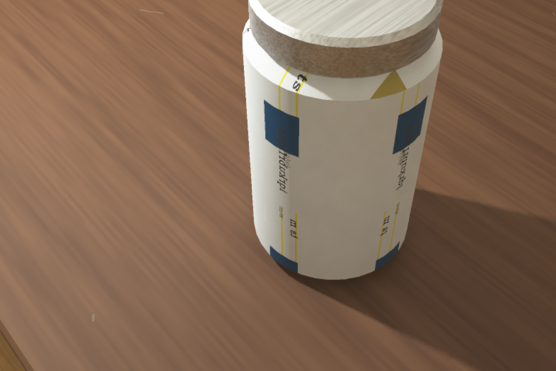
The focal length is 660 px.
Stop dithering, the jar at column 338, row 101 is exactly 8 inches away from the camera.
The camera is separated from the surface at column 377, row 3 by 8 inches.
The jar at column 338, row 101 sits 8 inches from the camera.
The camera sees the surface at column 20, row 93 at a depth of 14 inches.
